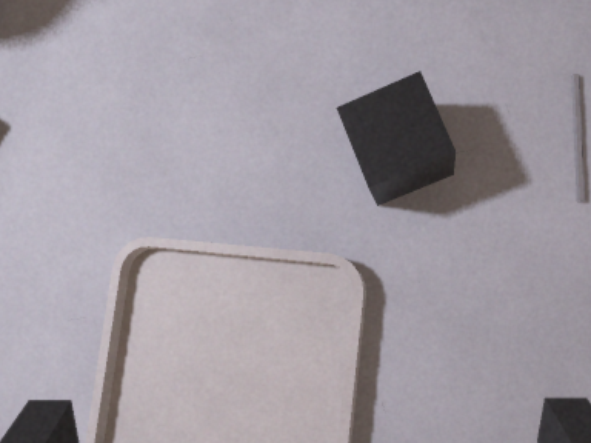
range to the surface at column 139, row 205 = 35 cm.
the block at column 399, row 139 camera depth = 28 cm.
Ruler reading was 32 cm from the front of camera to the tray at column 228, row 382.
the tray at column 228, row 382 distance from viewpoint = 32 cm.
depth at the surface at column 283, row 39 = 35 cm.
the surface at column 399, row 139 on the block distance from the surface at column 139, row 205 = 16 cm.
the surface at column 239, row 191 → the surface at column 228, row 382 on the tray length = 11 cm.
